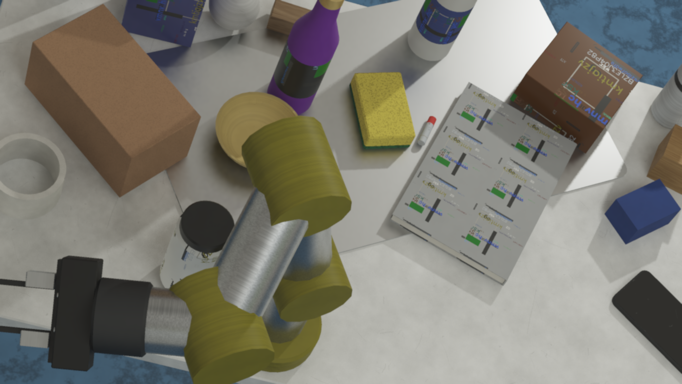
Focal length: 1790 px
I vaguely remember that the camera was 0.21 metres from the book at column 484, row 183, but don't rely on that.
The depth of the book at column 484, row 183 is 2.29 metres.
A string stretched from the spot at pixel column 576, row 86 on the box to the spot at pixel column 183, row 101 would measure 0.54 metres.
